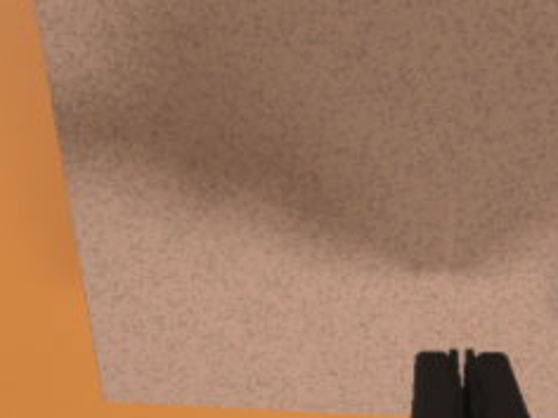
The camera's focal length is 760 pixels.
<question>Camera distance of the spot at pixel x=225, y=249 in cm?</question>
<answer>15.3cm</answer>
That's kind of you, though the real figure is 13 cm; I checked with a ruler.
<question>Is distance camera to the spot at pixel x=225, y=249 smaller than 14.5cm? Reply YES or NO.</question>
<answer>YES</answer>
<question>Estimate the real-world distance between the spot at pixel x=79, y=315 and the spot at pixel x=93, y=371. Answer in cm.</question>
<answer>1.6cm</answer>
